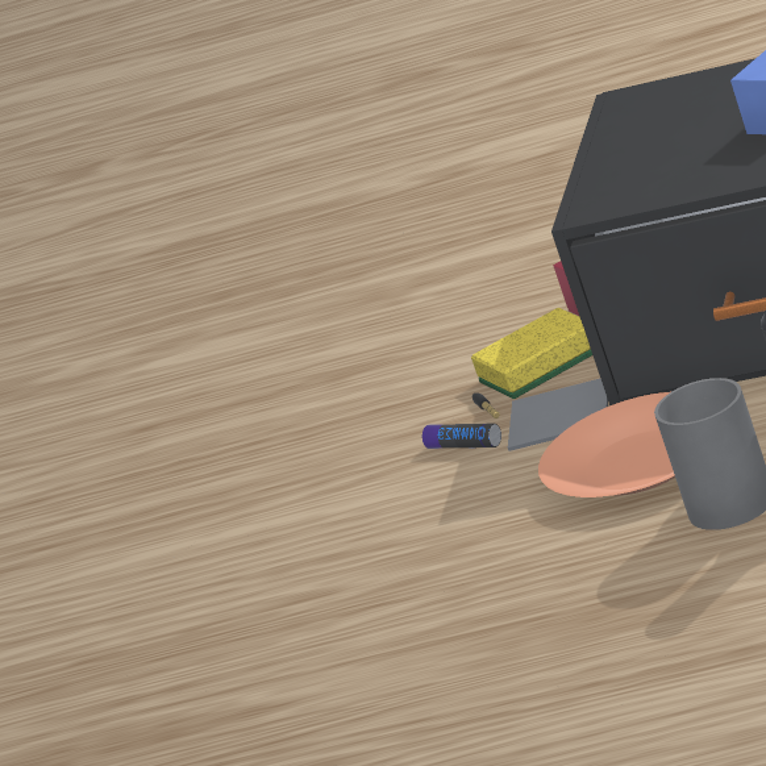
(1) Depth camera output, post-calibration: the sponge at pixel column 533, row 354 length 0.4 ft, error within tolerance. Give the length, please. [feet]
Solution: 0.4 ft
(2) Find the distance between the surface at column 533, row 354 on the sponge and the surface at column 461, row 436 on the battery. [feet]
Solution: 0.5 ft
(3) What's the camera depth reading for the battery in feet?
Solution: 13.6 ft
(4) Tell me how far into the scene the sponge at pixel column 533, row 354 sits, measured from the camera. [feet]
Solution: 13.9 ft
